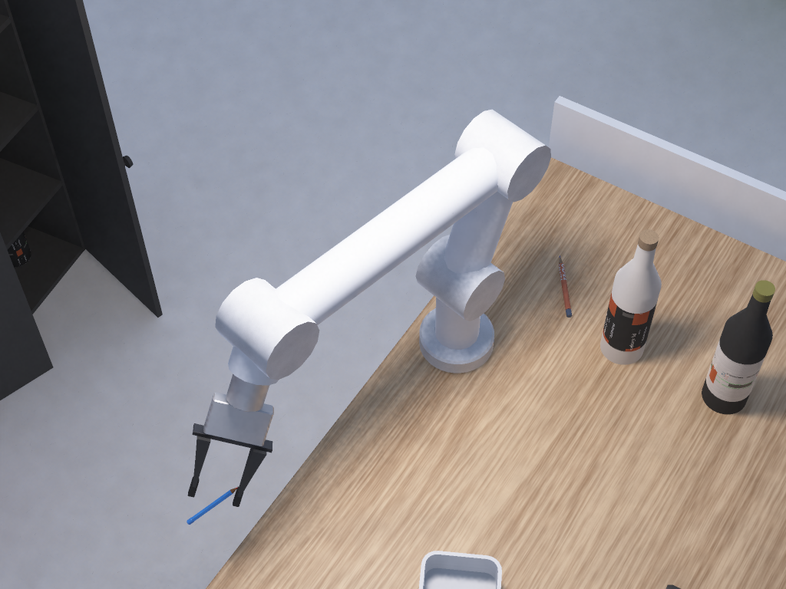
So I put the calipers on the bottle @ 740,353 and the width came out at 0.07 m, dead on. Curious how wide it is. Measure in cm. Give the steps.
Real size ≈ 7.0 cm (given)
Answer: 7.0 cm
